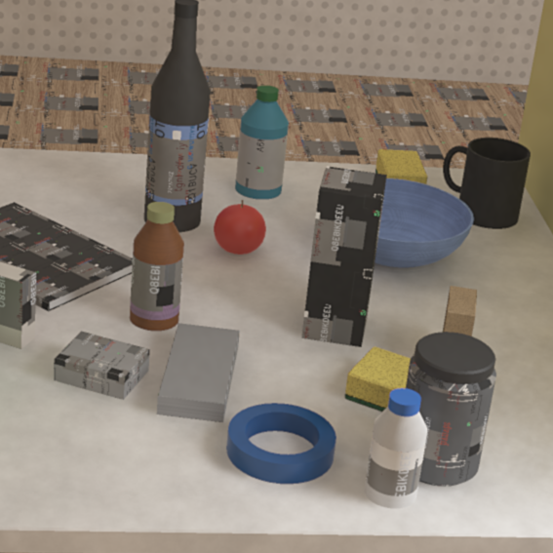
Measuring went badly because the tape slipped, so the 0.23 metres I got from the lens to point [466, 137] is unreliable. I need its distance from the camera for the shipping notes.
approximately 4.15 metres
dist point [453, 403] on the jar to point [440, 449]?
approximately 0.05 metres
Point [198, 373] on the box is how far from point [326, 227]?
approximately 0.22 metres
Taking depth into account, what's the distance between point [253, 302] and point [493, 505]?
approximately 0.45 metres
